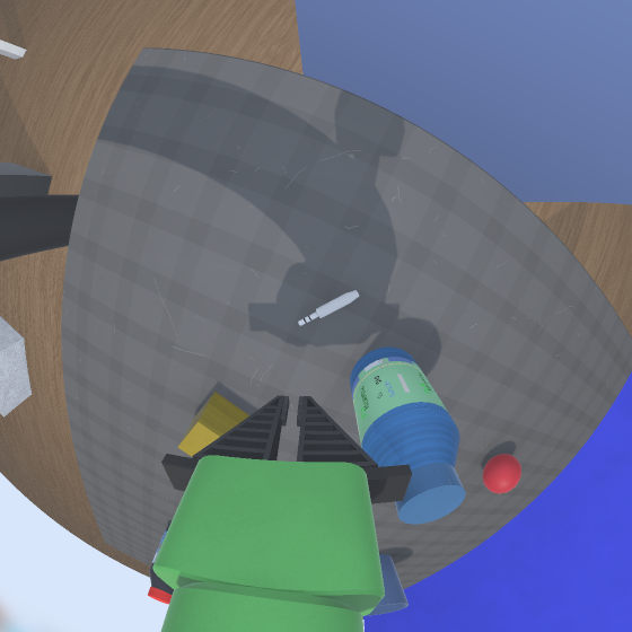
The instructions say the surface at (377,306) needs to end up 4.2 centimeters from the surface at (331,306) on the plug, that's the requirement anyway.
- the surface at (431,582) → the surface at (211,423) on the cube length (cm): 62.4
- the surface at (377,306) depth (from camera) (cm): 17.6
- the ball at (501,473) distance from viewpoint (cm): 19.5
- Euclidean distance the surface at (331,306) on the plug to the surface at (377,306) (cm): 3.1
